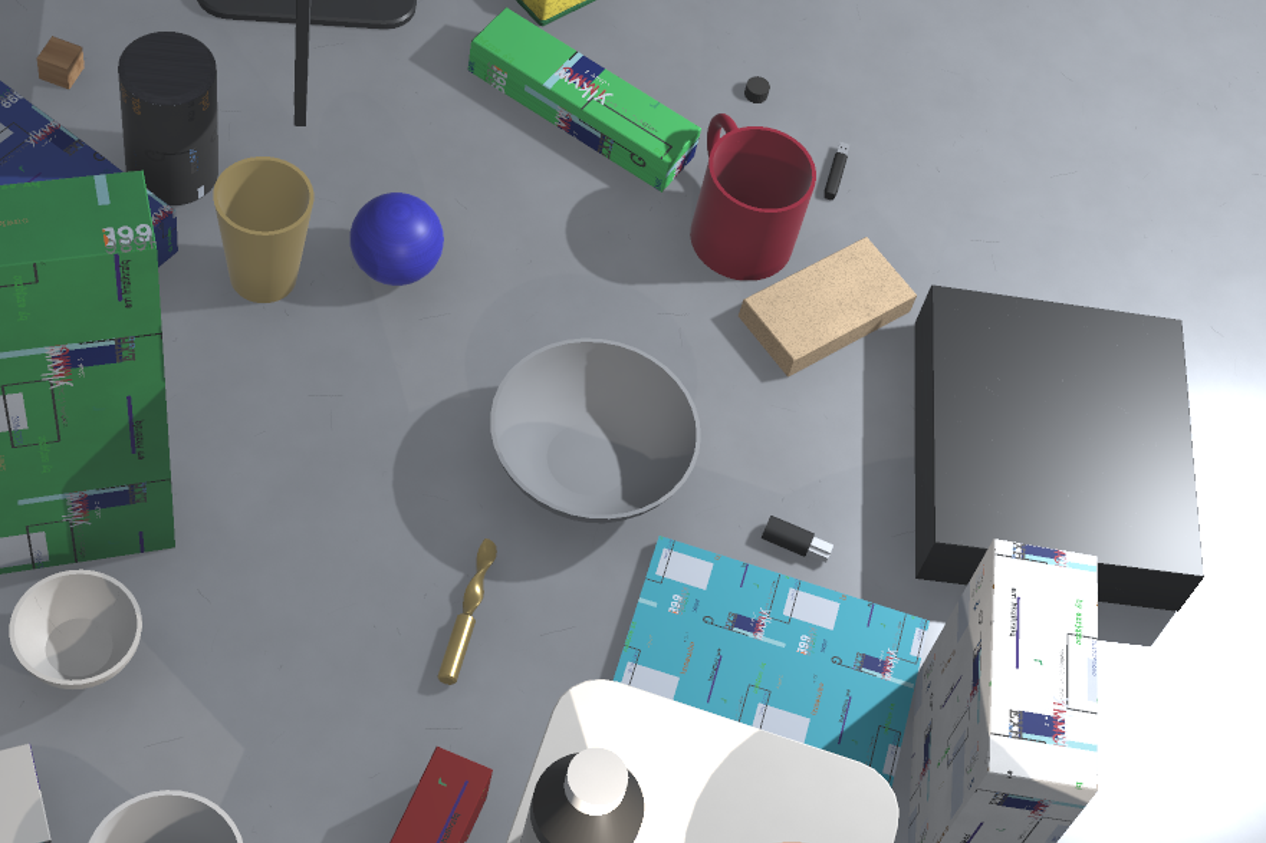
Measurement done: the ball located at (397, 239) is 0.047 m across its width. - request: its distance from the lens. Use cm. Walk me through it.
Real size ≈ 4.7 cm (from the question)
Endpoints: (363, 206), (428, 271)
Size in pixels = √((428 − 363)² + (271 − 206)²) = 92 px
Focal length ≈ 2220 px
Depth = focal length × real size ÷ size in pixels = 2220 × 4.7 ÷ 92 = 113.4 cm
